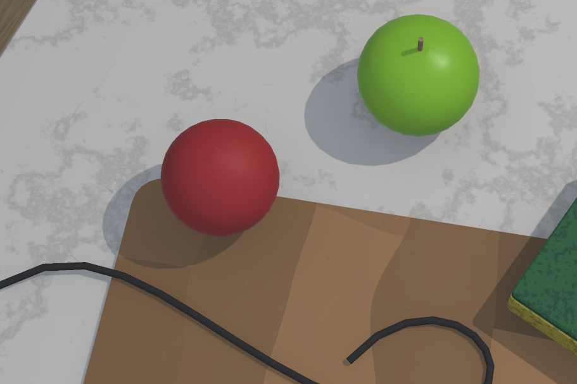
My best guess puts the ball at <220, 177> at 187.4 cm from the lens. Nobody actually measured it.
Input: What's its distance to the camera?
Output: Depth: 54 cm.
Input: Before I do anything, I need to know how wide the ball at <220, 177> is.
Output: It measures about 5.5 cm.
